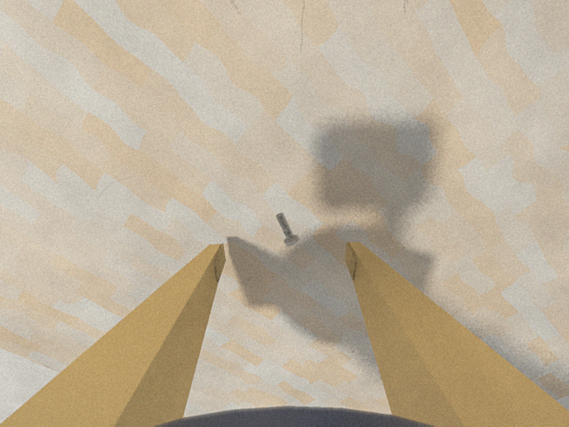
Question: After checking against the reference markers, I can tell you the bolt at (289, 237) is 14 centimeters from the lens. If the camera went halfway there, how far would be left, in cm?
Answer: 7 centimeters

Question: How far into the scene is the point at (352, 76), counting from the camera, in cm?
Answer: approximately 11 centimeters

